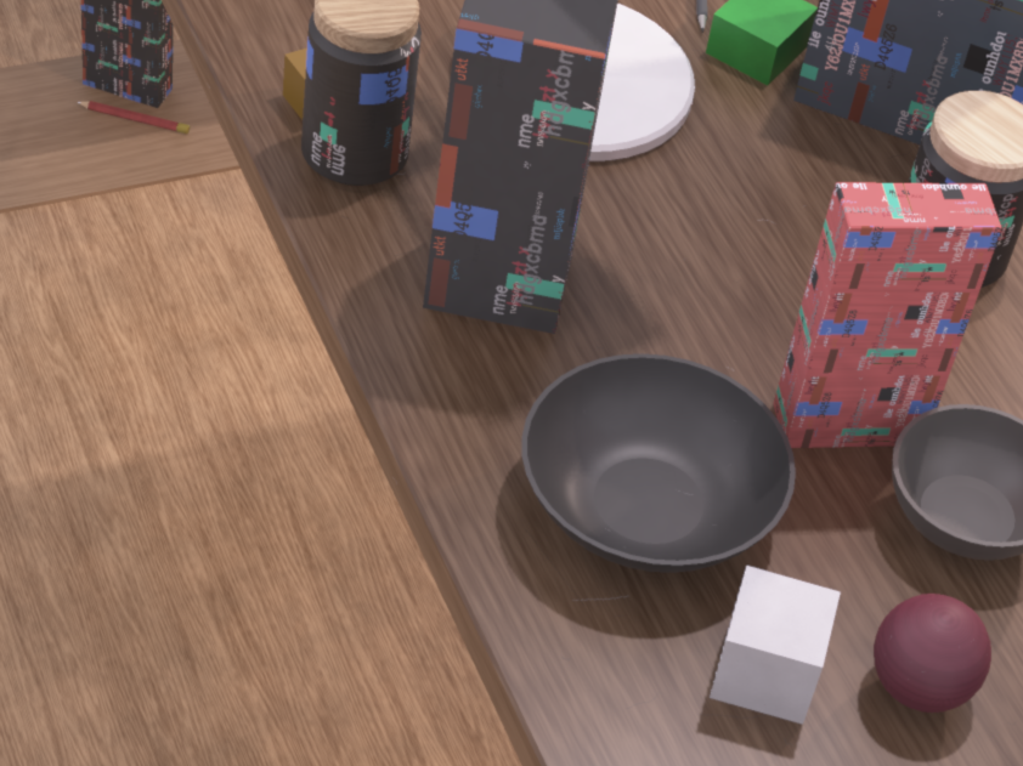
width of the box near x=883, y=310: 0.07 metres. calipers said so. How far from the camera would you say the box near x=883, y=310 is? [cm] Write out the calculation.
Real size = 7.0 cm, as given
Edge pixels: (804, 292), (962, 337)
Size in pixels = sqrt((962 - 804)**2 + (337 - 292)**2) = 164 px
Focal length ~ 2360 px
Depth = focal length * real size / size in pixels = 2360 * 7.0 / 164 = 100.7 cm
